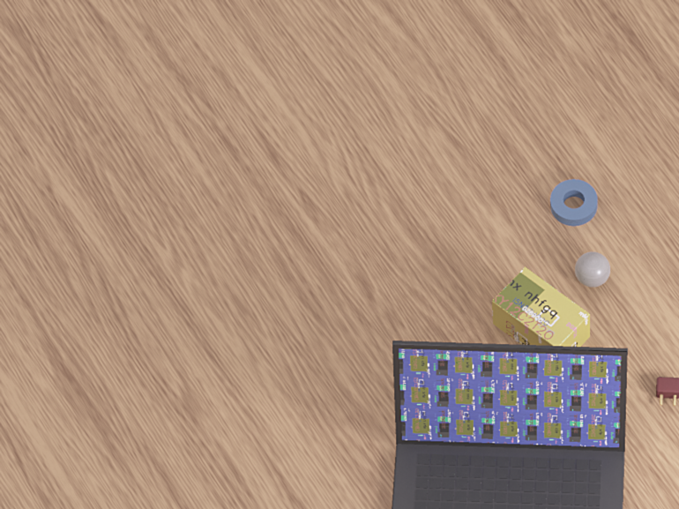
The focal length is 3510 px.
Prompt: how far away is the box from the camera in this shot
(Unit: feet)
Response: 16.7 ft

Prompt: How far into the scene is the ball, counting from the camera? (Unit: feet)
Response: 16.9 ft

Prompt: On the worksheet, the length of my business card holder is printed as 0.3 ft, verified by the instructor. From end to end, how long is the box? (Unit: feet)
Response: 0.5 ft

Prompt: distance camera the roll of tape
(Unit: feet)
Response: 17.1 ft

